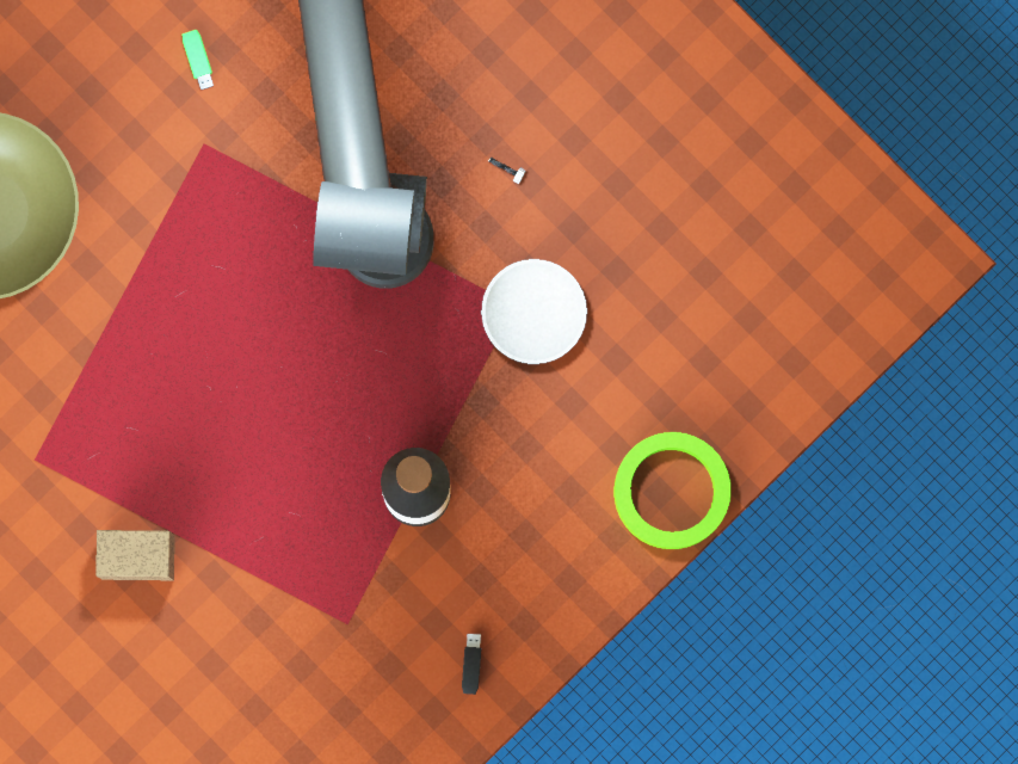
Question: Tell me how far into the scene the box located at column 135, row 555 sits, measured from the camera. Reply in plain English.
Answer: Close to 3.59 meters.

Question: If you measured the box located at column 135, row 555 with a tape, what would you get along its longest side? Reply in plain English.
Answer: It measures roughly 0.07 meters.

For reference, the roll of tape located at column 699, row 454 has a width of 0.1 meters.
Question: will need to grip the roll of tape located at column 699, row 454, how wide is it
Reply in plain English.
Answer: 0.1 meters wide.

